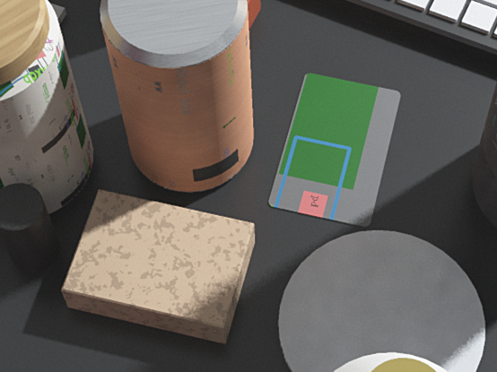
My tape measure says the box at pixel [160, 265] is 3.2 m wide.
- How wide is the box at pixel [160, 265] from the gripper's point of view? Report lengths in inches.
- About 3.2 inches, going by the photo. Is 3.2 m a typo?
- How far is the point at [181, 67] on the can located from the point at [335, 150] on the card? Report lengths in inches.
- Looks like 5.5 inches.
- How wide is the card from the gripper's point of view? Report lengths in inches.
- Approximately 2.1 inches.
